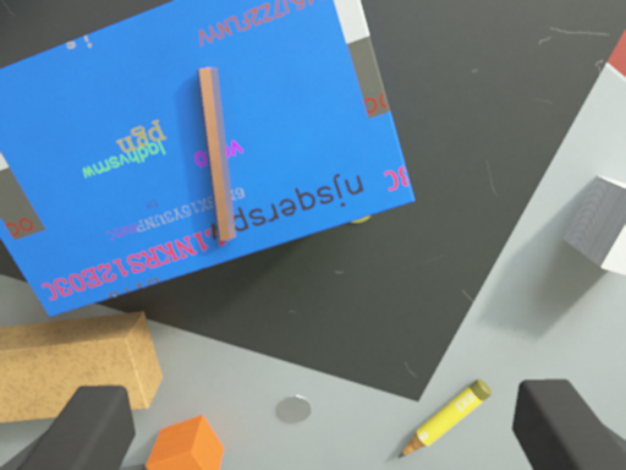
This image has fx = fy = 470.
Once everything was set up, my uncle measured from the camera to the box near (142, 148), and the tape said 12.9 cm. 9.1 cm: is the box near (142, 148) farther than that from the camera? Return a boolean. True
